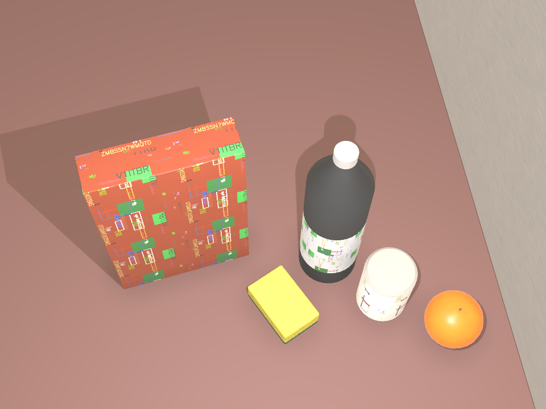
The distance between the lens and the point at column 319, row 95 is 53 in.
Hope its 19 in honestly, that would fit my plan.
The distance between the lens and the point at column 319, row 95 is 53 in.
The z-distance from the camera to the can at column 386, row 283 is 42 in.
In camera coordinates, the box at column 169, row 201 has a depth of 38 in.
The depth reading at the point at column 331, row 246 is 42 in.
